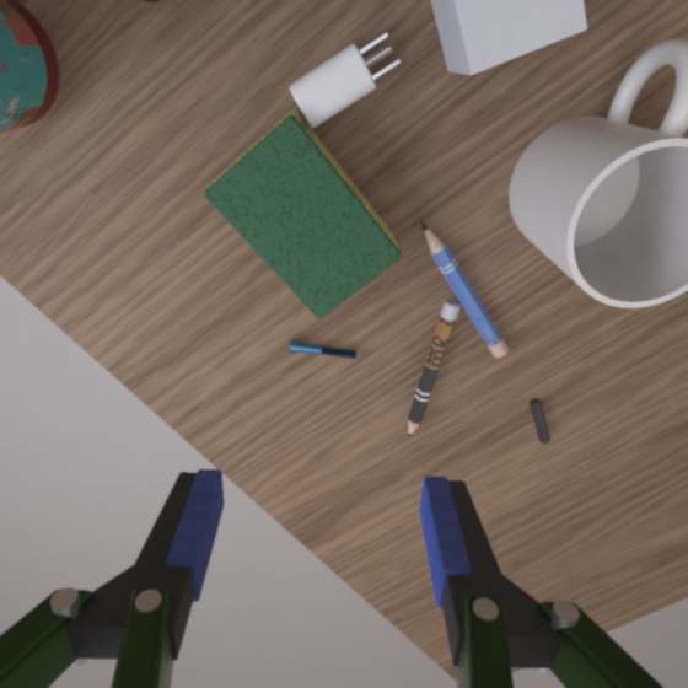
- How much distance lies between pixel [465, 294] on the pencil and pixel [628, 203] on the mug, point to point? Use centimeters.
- 10.5 cm
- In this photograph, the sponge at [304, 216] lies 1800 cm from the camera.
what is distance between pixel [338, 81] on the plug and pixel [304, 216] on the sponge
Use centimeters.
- 6.6 cm
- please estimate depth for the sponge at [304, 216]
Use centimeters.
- It looks closer to 28.3 cm, so I'd double-check that 1800 cm.
